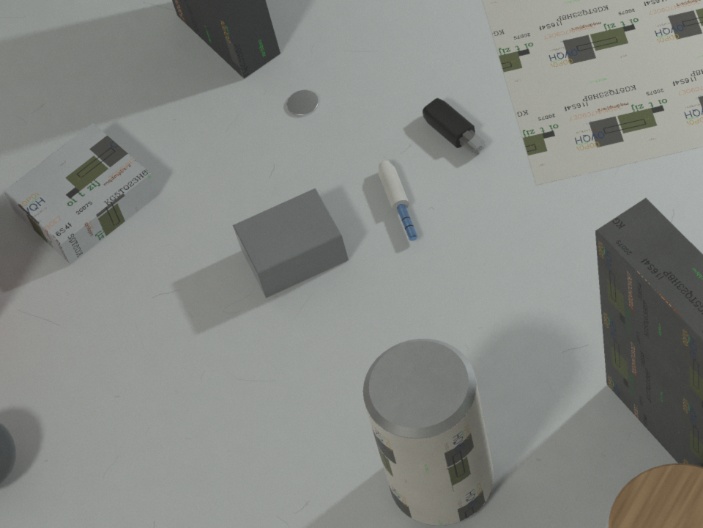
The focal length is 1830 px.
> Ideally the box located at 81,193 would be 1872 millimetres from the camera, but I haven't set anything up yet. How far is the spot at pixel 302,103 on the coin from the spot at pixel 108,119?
Around 148 millimetres.
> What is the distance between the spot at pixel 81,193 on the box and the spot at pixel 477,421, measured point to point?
Around 377 millimetres.
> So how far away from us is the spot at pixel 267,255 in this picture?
Around 1232 millimetres.
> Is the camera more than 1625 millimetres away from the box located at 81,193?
No.
